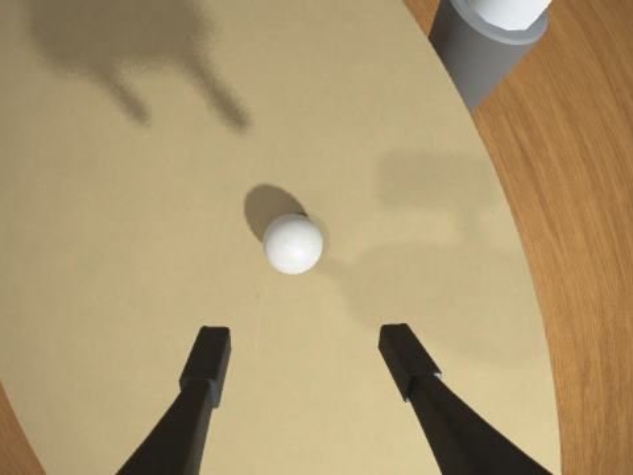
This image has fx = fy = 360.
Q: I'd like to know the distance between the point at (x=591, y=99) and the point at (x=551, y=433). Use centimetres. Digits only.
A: 110.7
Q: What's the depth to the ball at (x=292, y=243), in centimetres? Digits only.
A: 21.6
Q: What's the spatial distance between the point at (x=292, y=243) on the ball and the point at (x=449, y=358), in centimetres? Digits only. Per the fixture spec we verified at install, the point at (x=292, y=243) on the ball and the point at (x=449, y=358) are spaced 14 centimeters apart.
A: 14
